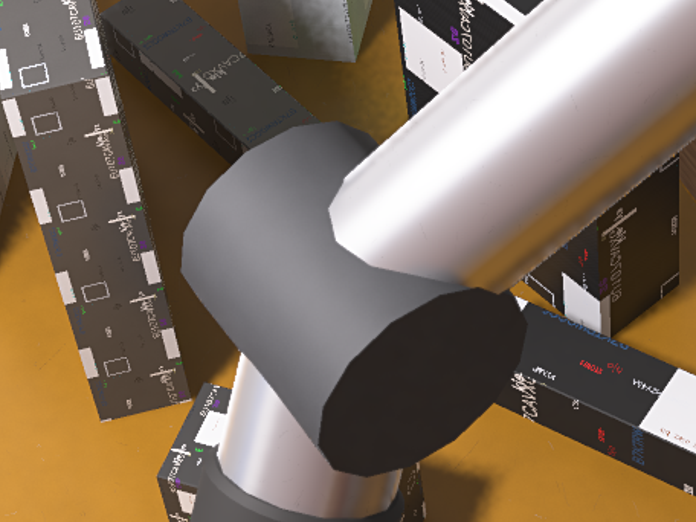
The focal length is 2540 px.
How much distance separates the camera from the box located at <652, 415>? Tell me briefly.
1339 millimeters or so.
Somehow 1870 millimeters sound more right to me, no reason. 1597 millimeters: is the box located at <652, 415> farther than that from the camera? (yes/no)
No.
